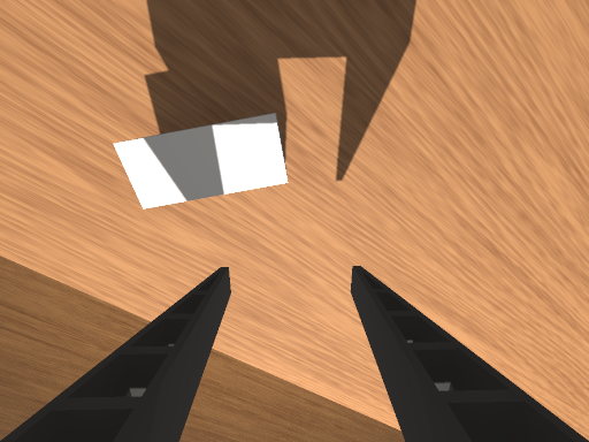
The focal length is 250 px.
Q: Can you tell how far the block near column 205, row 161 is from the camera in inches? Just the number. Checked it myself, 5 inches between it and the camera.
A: 5
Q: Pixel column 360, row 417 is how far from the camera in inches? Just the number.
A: 64
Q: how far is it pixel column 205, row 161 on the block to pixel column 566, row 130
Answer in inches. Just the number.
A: 10
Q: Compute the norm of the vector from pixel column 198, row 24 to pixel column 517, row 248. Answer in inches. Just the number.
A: 12
